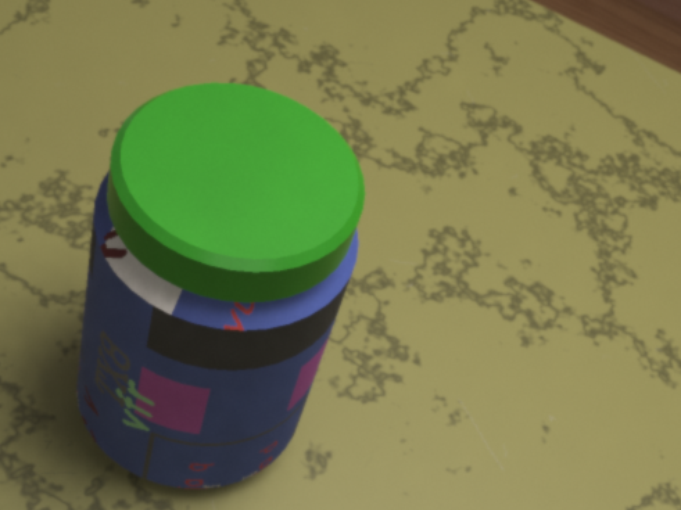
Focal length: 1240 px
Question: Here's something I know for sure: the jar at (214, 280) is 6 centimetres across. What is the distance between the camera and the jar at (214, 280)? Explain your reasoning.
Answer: True size = 6.0 cm (given)
Endpoints: (87, 270), (340, 302)
Apparent size = sqrt((340 - 87)^2 + (302 - 270)^2) = 255 px
Distance from the camera = focal length * true size / apparent size = 1240 * 6.0 / 255 = 29.2 cm
